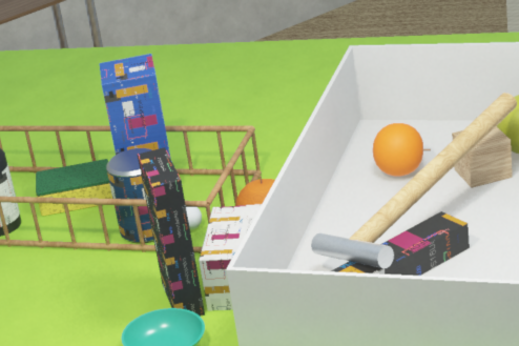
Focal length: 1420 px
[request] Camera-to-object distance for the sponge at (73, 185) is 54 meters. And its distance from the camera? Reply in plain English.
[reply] It looks closer to 2.01 meters, so I'd double-check that 54 meters.
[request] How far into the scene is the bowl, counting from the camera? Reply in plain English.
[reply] It's roughly 1.7 meters from the lens.
